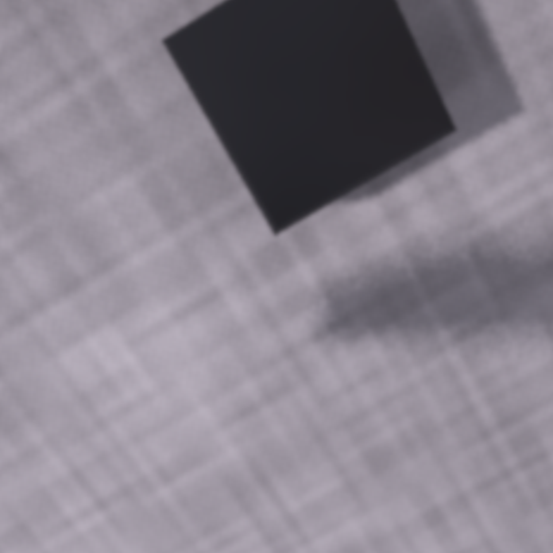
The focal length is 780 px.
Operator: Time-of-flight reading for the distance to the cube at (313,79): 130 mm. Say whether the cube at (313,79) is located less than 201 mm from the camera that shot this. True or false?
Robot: true
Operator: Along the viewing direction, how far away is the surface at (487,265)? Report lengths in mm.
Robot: The camera is separated from the surface at (487,265) by 170 mm.
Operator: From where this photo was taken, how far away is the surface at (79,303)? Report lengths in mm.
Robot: Relative to the camera, the surface at (79,303) sits at a depth of 173 mm.
